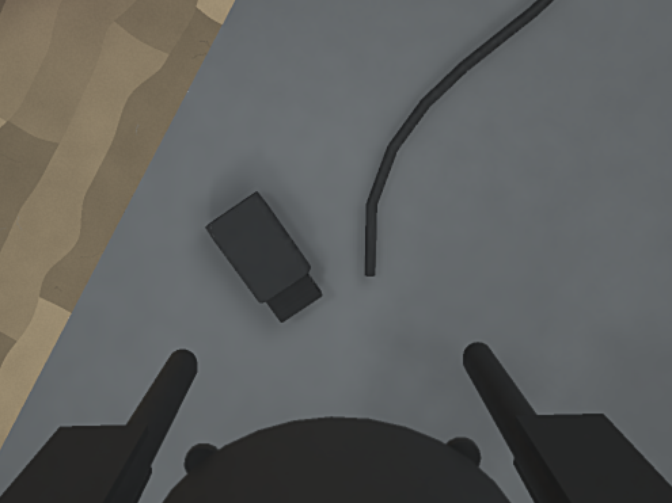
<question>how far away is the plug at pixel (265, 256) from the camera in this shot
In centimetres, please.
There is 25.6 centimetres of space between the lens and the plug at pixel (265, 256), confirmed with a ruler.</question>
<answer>25.6</answer>
